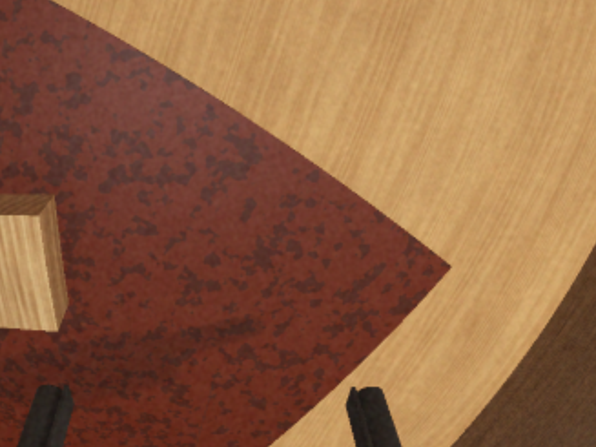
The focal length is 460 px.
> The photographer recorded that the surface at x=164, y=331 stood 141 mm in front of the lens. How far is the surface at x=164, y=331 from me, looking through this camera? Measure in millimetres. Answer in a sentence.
Measured from the camera, the surface at x=164, y=331 is 141 mm away.
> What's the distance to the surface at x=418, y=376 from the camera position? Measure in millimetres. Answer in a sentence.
The camera is separated from the surface at x=418, y=376 by 175 mm.
